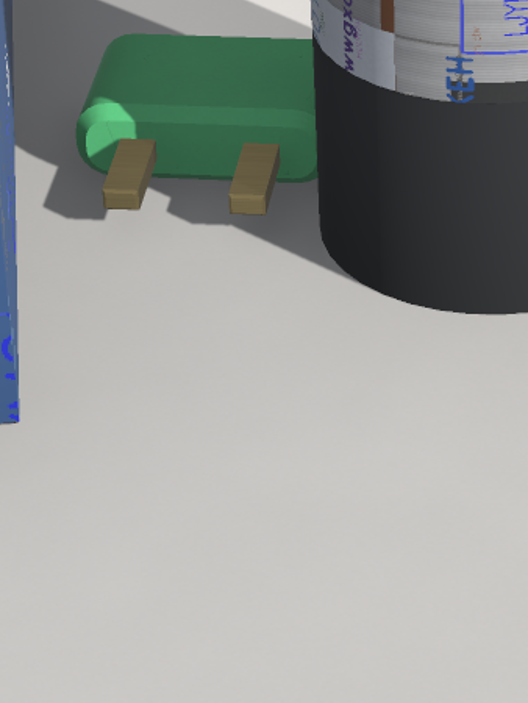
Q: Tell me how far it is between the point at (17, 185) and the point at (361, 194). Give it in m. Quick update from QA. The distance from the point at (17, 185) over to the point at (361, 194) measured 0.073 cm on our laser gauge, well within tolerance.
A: That 0.073 cm doesn't fit this picture. I'd estimate 0.073 meters.
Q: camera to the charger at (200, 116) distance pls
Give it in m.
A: 0.585 meters from the camera.
